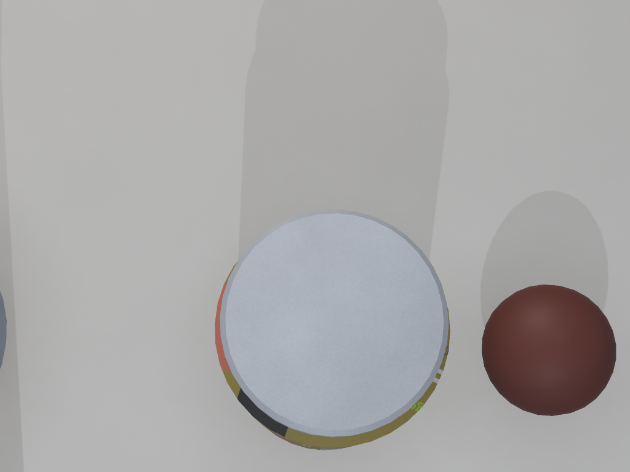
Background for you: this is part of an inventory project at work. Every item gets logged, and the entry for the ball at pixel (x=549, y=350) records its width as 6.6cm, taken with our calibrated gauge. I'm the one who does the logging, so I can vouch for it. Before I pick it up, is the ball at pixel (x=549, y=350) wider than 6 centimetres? Yes.
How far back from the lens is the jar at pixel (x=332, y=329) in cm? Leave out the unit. 36.9
